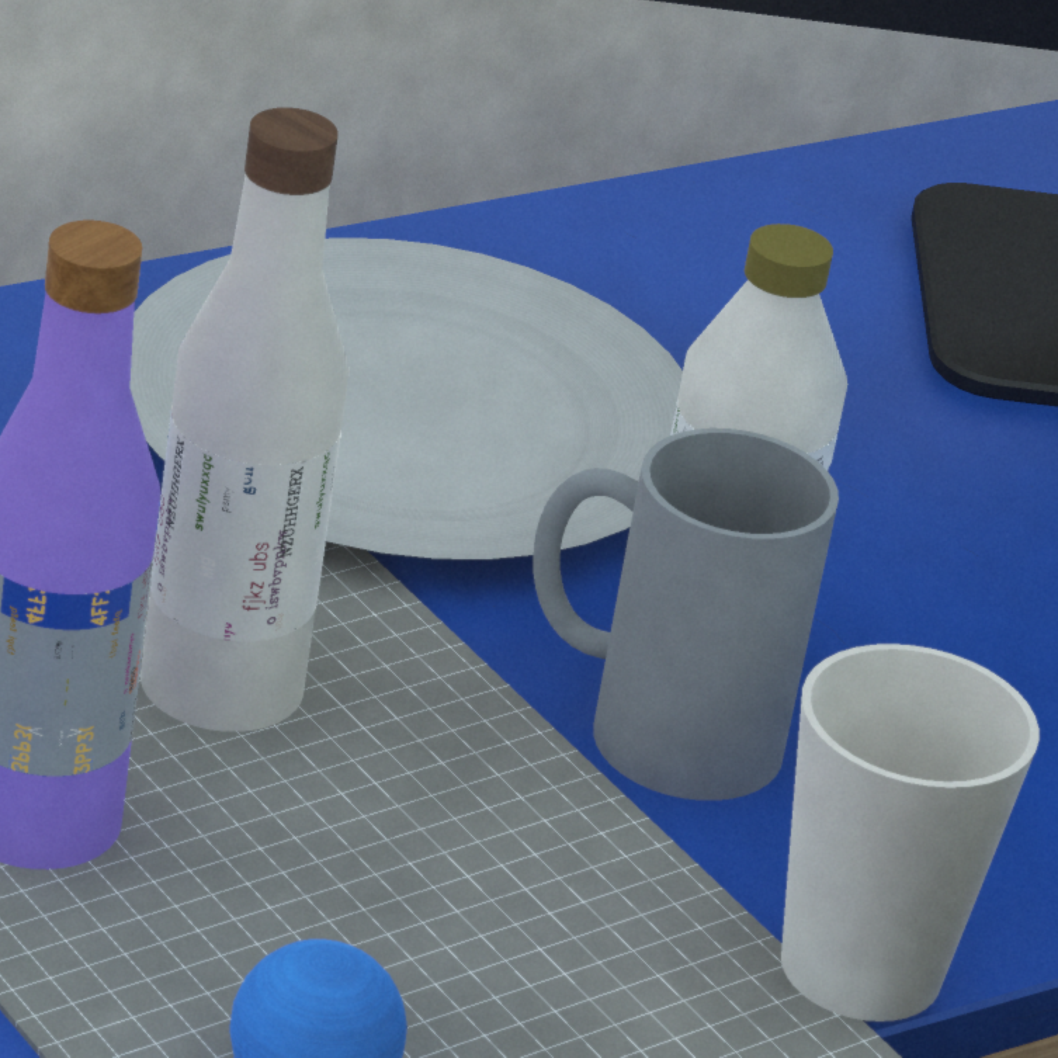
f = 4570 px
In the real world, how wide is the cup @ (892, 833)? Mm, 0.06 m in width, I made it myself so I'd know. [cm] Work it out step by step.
Actual size = 6.0 cm (as stated)
No estimate is needed, so the answer is 6.0 cm.
